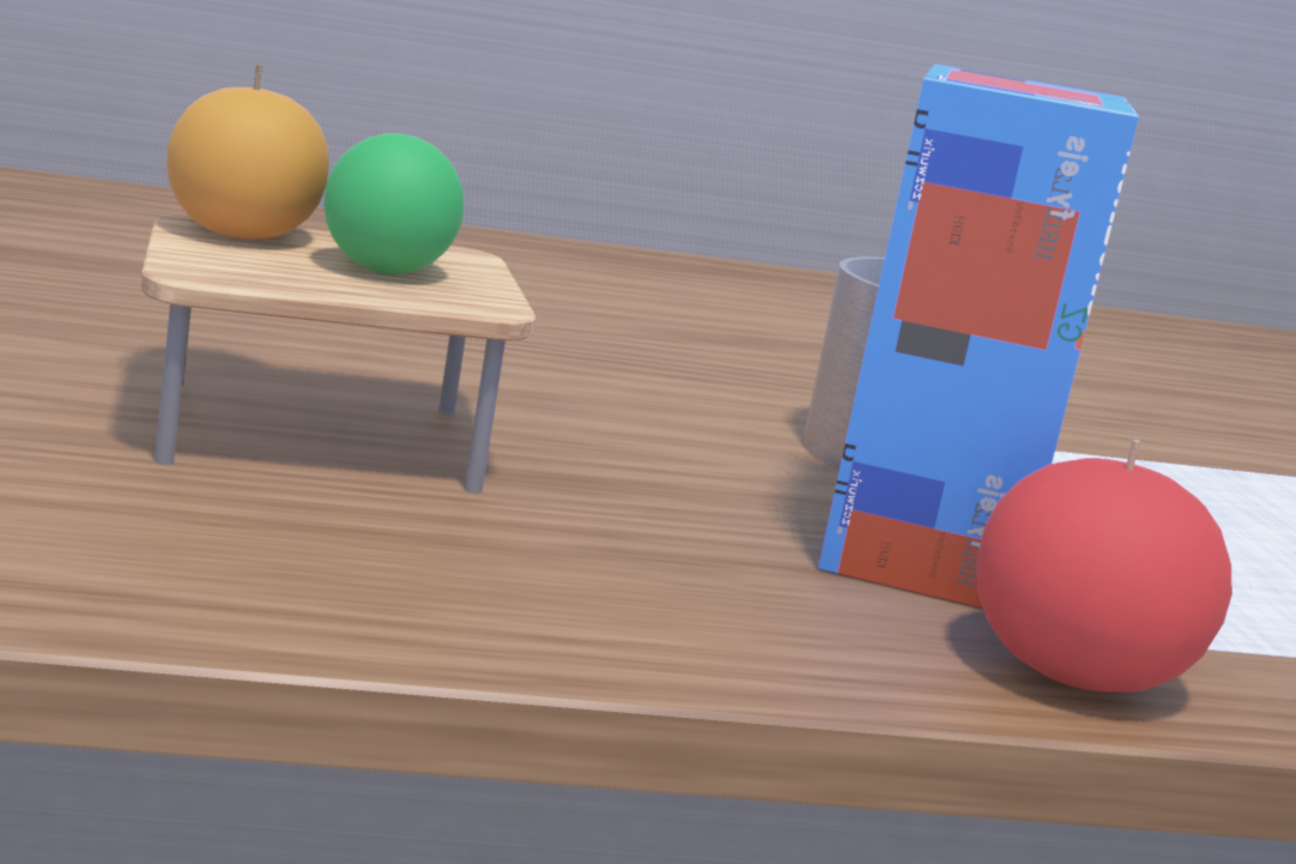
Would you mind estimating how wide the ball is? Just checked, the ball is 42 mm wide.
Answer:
42 mm
